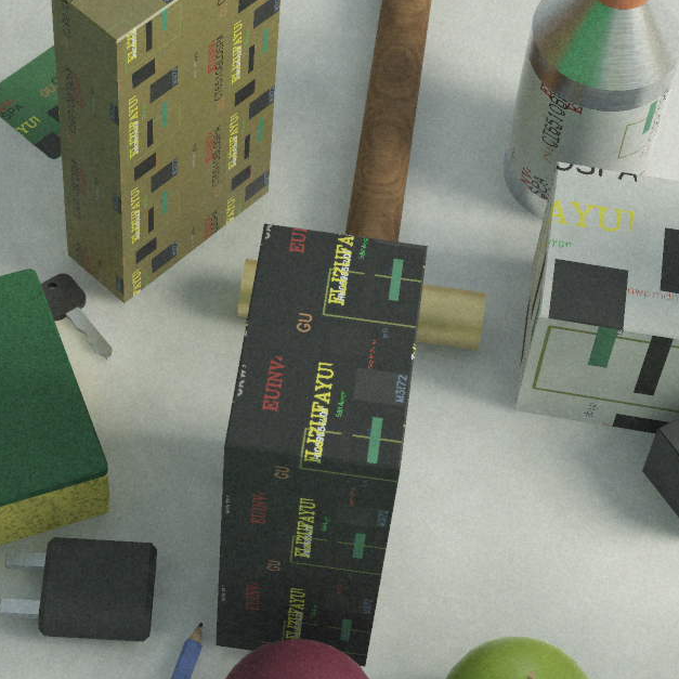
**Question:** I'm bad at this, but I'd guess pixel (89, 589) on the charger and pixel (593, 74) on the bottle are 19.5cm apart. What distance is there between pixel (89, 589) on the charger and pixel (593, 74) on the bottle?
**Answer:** 31.2cm.

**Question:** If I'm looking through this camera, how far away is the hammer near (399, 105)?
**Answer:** 101.6cm.

